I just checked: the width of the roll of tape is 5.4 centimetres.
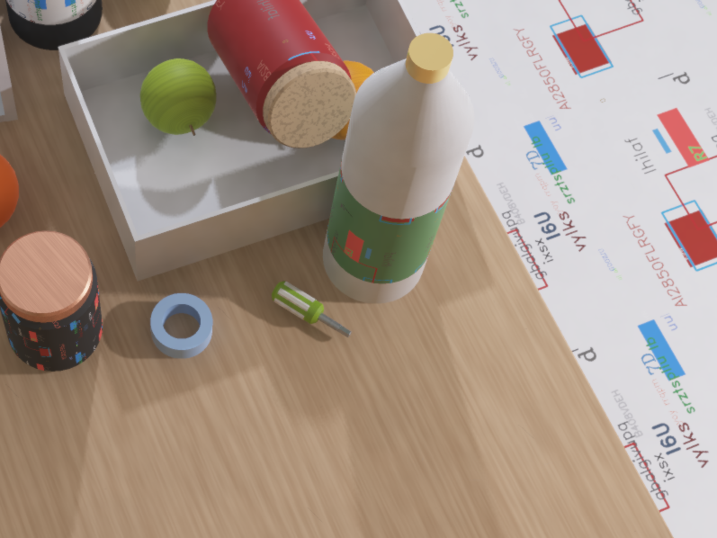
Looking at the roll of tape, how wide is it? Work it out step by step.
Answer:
Actual span = 5.4 cm (as stated)
So the width is 5.4 cm.
